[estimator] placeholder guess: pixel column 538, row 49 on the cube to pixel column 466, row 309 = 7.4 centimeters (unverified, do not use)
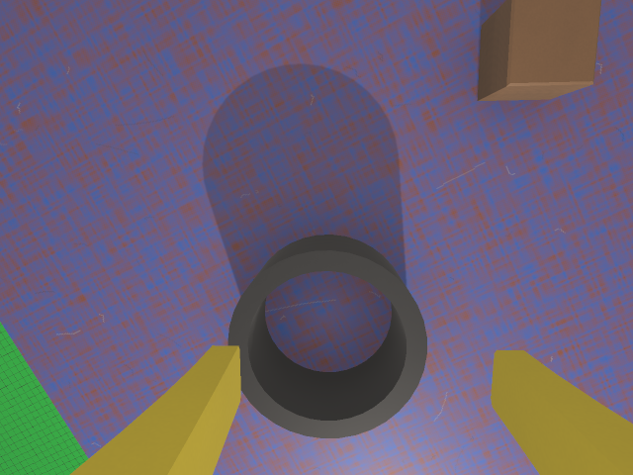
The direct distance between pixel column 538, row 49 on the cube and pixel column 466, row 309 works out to 13.8 centimeters.
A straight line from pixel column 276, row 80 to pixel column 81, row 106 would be 11.2 centimeters long.
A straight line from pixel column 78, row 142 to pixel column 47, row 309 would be 10.4 centimeters long.
